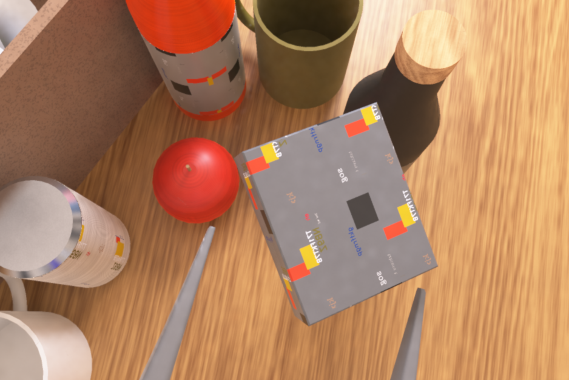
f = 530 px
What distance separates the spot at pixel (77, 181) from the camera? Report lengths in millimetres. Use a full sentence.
The range from the camera to the spot at pixel (77, 181) is 457 mm.

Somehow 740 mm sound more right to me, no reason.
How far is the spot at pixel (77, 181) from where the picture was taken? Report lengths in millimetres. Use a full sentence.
The camera is separated from the spot at pixel (77, 181) by 457 mm.

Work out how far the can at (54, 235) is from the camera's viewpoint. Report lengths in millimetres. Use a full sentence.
The camera sees the can at (54, 235) at a depth of 332 mm.

